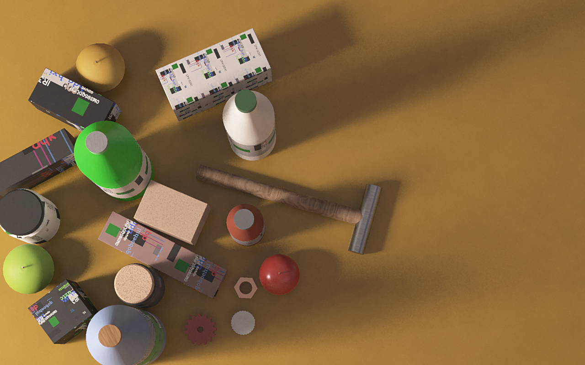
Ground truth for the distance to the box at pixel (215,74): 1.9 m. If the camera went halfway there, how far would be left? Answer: 0.95 m.
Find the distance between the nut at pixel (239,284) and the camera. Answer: 1.93 m.
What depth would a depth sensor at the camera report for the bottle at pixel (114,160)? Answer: 1.71 m.
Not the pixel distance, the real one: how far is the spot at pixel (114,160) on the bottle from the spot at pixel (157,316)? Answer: 0.34 m.
